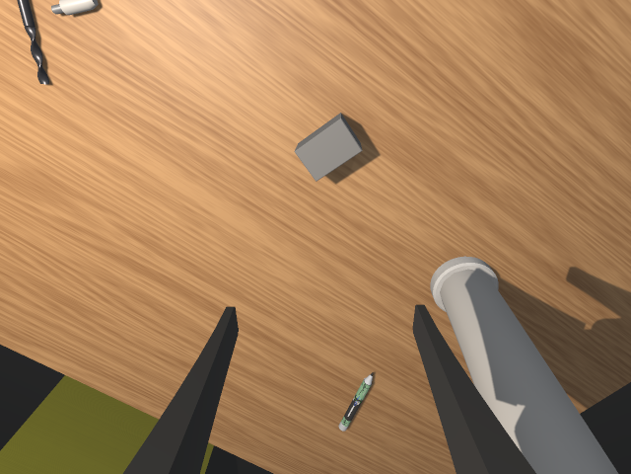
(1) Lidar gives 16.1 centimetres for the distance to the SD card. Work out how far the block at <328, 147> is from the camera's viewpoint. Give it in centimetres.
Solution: 41.2 centimetres.
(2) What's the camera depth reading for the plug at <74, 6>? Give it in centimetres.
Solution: 39.2 centimetres.
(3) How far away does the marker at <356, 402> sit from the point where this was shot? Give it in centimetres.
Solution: 63.5 centimetres.
